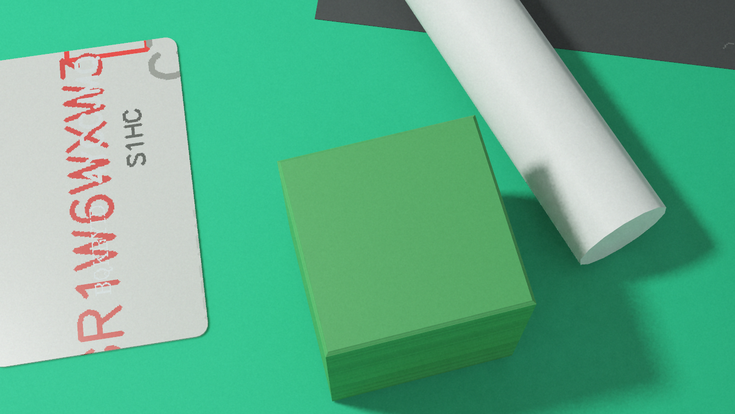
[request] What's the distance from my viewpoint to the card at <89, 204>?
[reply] 292 mm
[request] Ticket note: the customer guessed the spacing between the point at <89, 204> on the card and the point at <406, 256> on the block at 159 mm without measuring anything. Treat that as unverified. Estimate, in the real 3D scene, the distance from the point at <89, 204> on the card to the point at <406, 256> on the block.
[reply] 97 mm
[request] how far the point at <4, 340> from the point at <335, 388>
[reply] 85 mm
